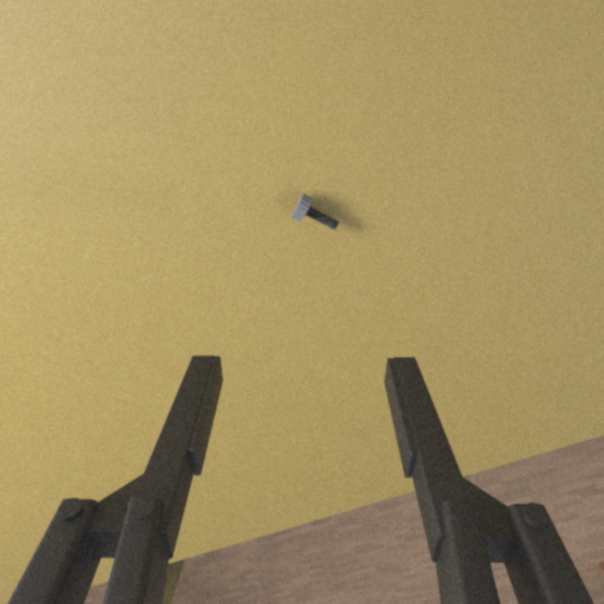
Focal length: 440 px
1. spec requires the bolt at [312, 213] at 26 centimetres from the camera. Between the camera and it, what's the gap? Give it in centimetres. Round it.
24
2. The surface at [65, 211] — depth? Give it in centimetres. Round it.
26
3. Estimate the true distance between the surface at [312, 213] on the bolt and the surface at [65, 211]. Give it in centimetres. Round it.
15
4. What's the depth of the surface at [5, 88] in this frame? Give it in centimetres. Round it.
23
